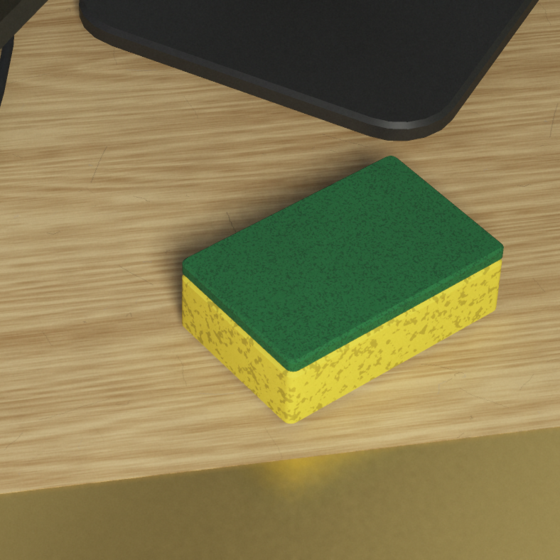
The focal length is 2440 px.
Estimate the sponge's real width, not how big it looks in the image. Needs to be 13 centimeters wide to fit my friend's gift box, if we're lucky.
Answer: Something like 7.2 centimeters.
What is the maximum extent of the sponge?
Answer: Looks like 10.7 centimeters.
